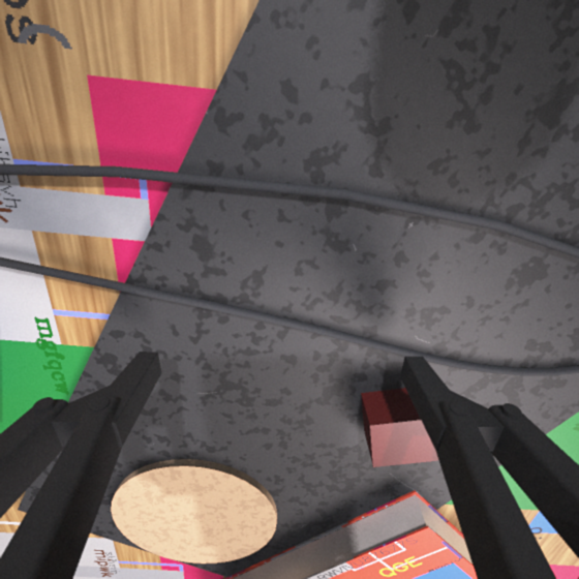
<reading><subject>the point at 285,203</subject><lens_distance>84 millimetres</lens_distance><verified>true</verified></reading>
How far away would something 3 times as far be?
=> 252 millimetres
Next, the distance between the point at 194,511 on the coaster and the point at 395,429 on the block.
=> 101 millimetres
